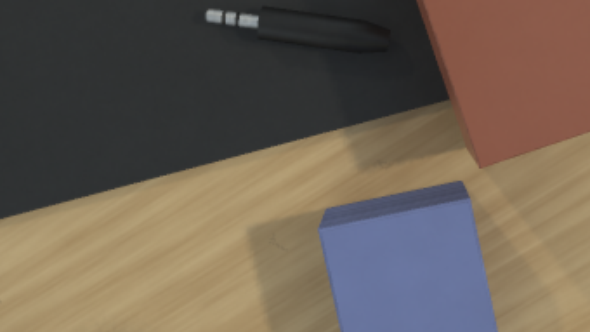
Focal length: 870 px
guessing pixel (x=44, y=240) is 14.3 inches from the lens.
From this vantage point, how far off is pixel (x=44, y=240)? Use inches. 9.6 inches
